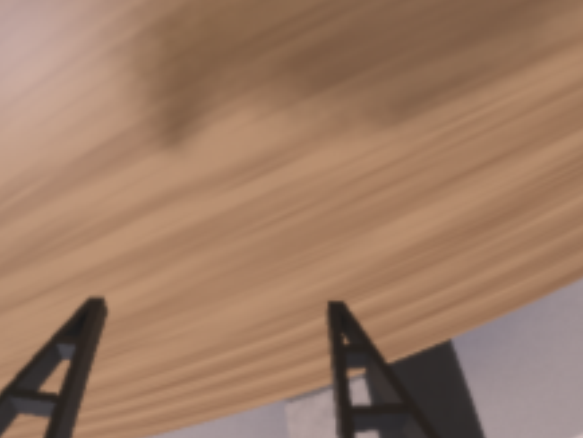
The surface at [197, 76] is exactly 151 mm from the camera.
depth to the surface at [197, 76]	151 mm
